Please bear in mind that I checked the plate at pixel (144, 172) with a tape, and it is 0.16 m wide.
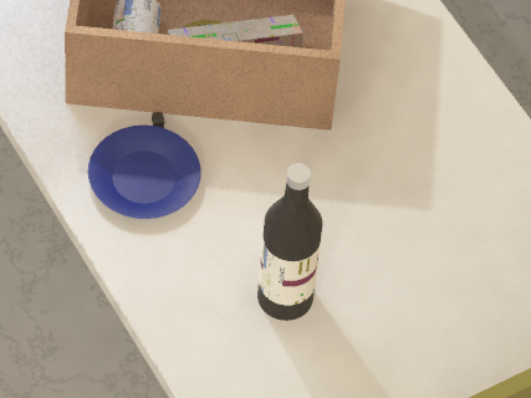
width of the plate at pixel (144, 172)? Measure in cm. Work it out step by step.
Physical span = 16.0 cm (from the question)
Answer: 16.0 cm
